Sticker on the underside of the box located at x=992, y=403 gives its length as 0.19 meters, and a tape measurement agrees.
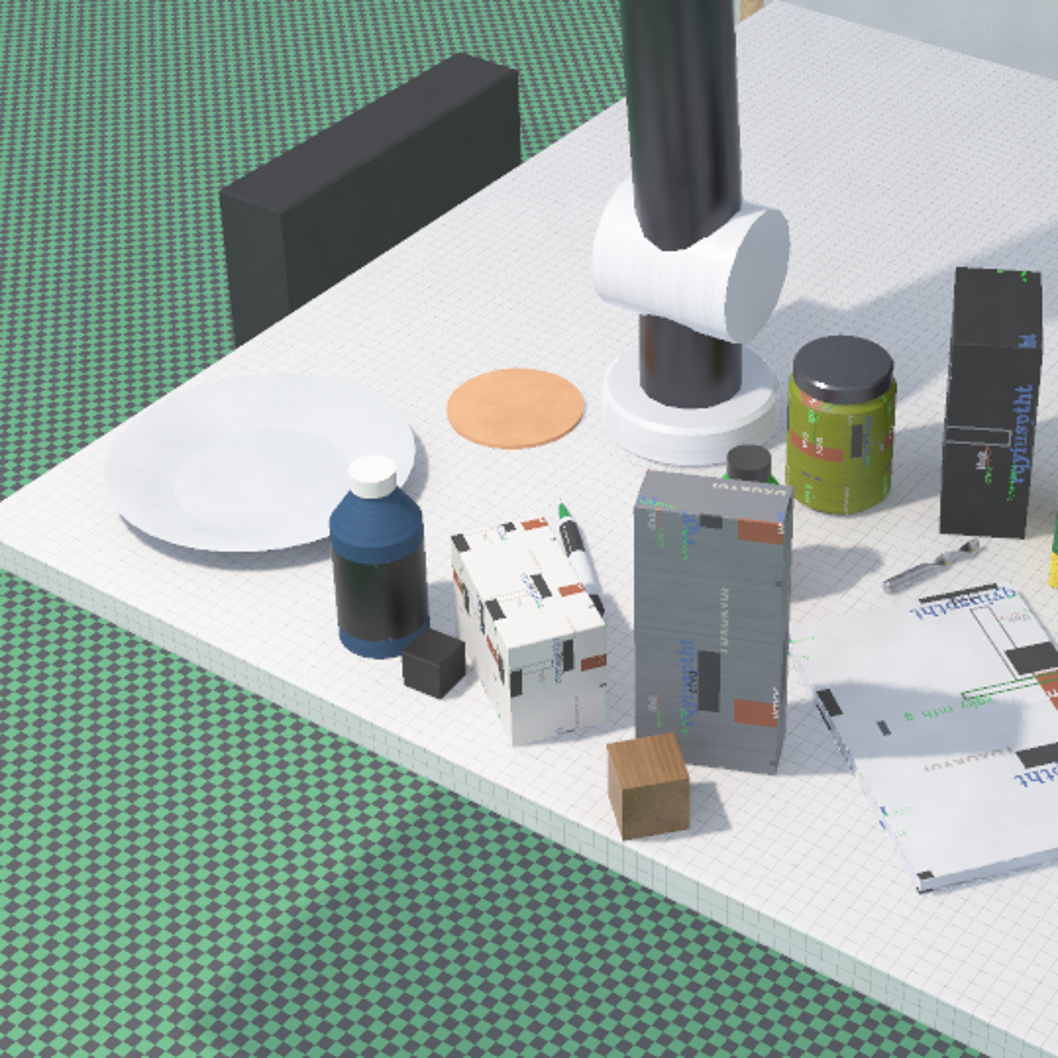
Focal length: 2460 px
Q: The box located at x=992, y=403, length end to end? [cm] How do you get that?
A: True size ~ 19.0 cm (as stated)
Answer: 19.0 cm
